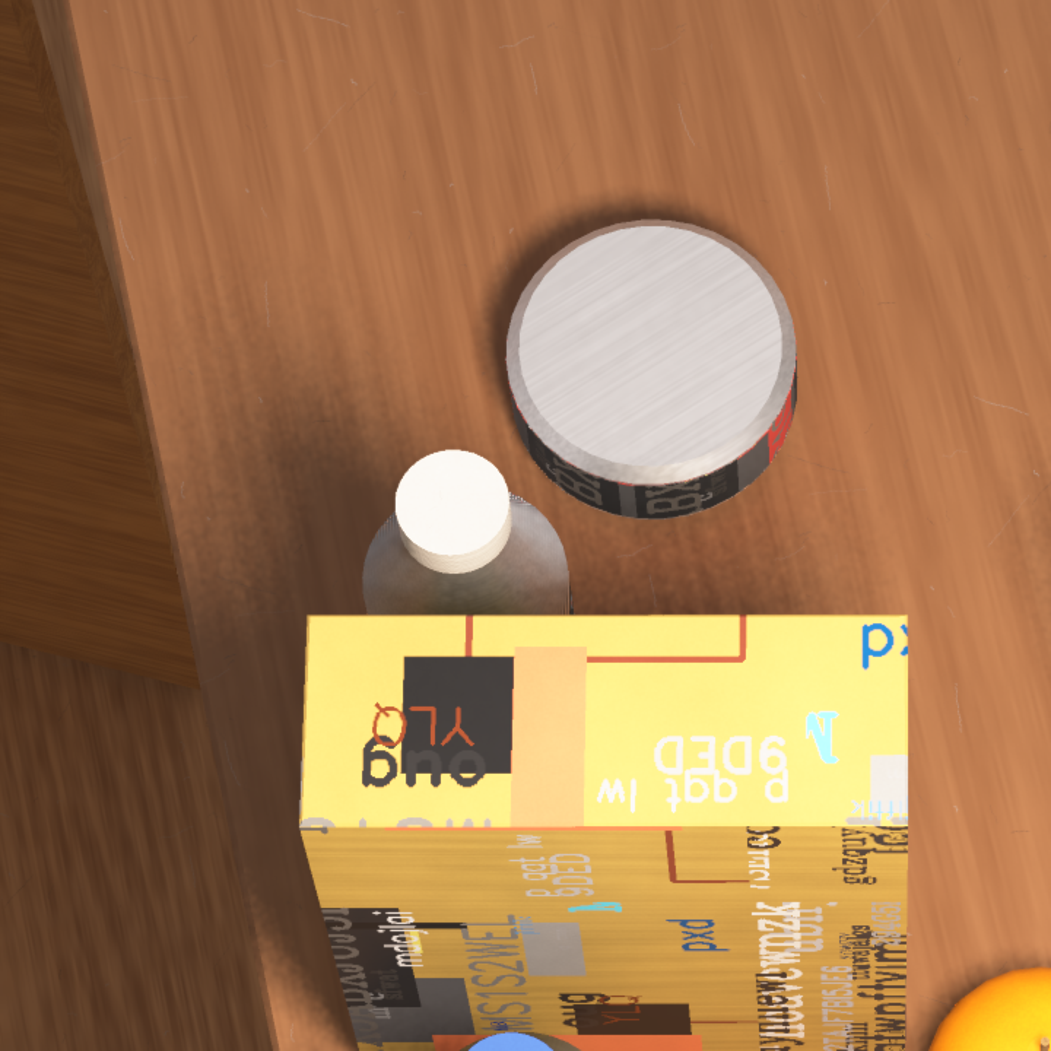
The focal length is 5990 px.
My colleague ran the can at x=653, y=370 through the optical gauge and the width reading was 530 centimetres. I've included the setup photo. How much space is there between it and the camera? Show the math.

530 centimetres can't be right, so I'll go by the picture.
Actual size ≈ 8.4 cm
Opposite edges: (507, 370), (796, 370)
Size in pixels = 796 − 507 = 289 px
Depth = focal length × actual size ÷ size in pixels = 5990 × 8.4 ÷ 289 = 174.1 cm
